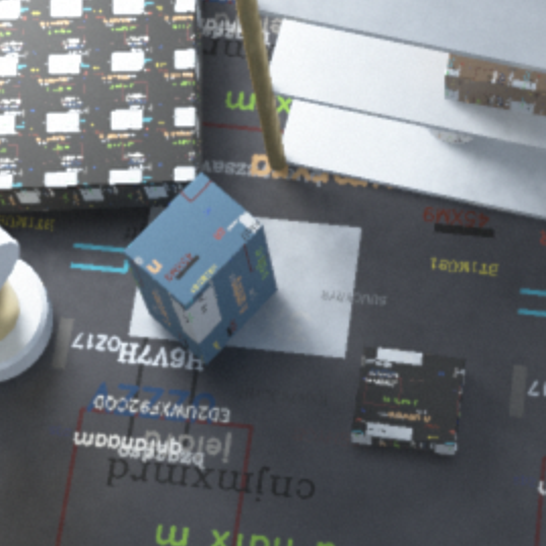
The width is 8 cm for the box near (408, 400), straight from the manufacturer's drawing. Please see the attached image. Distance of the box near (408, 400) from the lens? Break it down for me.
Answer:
Actual size ≈ 8.0 cm, as given
Edges: (358, 394), (459, 406)
Size in pixels = sqrt((459 - 358)^2 + (406 - 394)^2) = 102 px
Focal length ≈ 2100 px
Depth = focal length * actual size / size in pixels = 2100 * 8.0 / 102 = 164.7 cm
